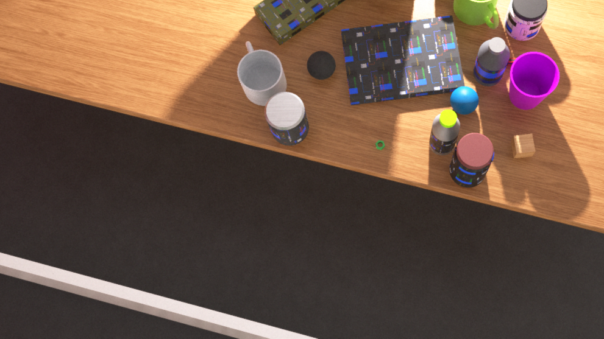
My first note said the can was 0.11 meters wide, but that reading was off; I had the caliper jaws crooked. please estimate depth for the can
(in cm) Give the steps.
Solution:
Actual size ≈ 7.0 cm
Edge pixels: (268, 124), (305, 113)
Size in pixels = √((305 − 268)² + (124 − 113)²) = 39 px
Focal length ≈ 850 px
Depth = focal length × actual size / size in pixels = 850 × 7.0 / 39 = 152.6 cm
